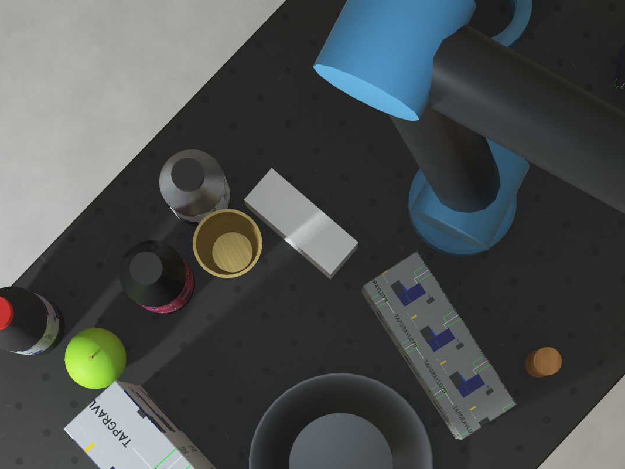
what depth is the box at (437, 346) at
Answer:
1.74 m
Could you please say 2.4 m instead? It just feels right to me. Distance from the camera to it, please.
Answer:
1.74 m
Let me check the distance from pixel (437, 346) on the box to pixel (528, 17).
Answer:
0.34 m
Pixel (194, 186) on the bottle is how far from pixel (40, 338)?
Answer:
0.21 m
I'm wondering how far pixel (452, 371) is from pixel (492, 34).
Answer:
0.36 m
